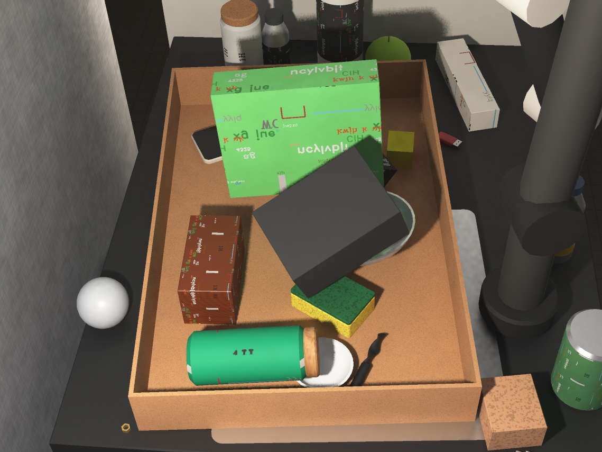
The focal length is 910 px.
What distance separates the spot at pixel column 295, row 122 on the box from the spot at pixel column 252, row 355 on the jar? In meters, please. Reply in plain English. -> approx 0.316 m
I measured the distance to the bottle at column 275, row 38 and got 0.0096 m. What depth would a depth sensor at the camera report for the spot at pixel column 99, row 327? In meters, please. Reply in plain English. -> 1.163 m from the camera.
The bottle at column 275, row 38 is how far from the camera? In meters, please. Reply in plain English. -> I think there's been a mix-up: it looks like 1.454 m, not 0.0096 m.
